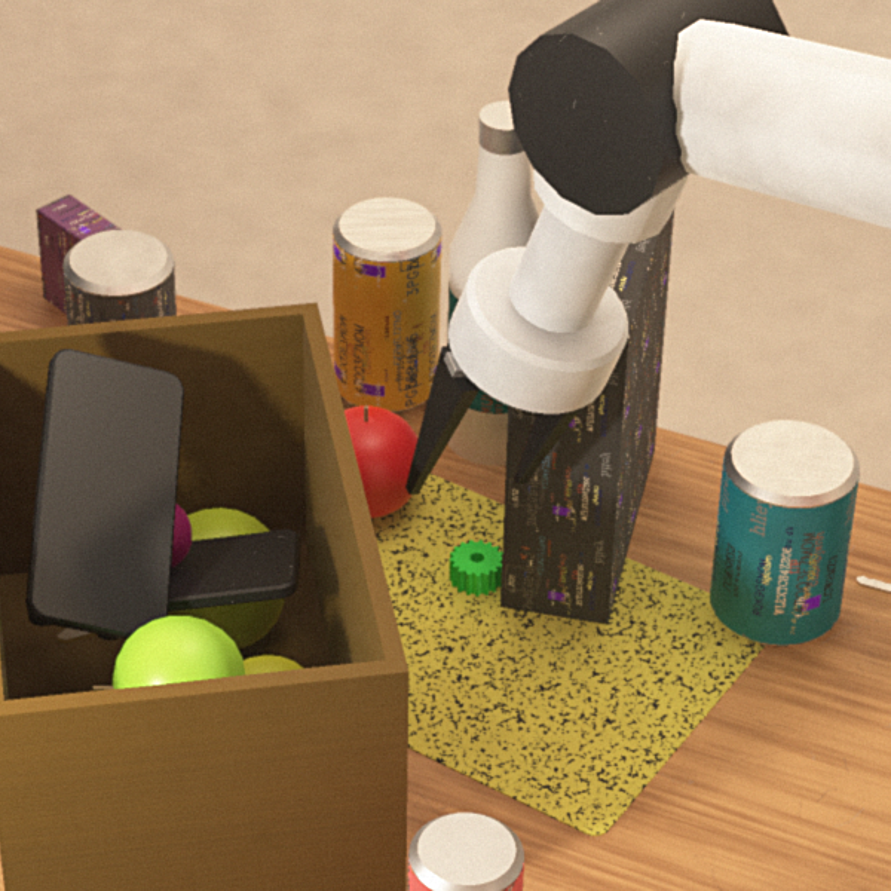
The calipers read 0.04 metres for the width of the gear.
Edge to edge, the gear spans 0.04 metres.
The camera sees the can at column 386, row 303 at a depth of 2.39 metres.
